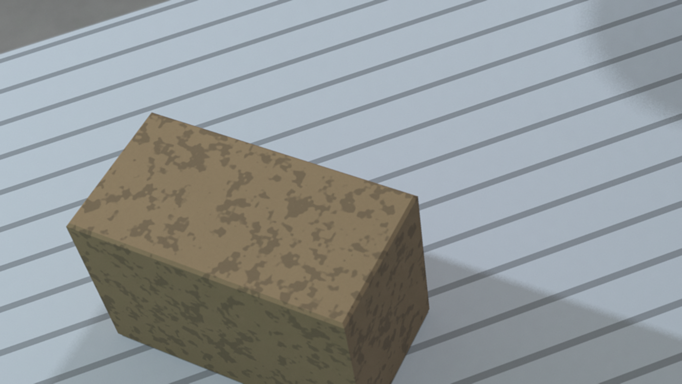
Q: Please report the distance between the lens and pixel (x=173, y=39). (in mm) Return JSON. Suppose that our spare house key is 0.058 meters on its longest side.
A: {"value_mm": 403}
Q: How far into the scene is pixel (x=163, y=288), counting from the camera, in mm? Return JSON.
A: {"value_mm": 295}
